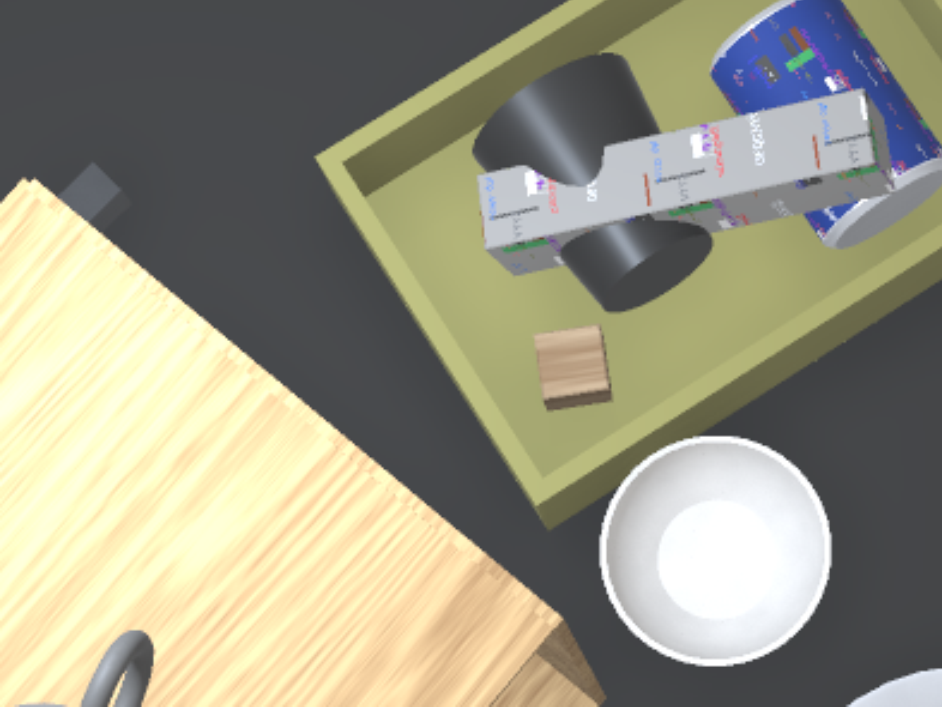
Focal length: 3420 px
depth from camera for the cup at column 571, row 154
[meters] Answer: 1.61 m.
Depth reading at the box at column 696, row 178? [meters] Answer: 1.6 m.
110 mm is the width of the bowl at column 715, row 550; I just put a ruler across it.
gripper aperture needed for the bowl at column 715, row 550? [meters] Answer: 0.11 m.
